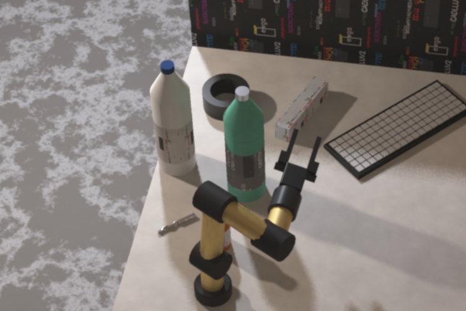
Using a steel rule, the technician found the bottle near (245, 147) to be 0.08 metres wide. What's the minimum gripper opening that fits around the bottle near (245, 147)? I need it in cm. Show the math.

True span = 8.0 cm (from the question)
No estimate is needed, so the answer is 8.0 cm.
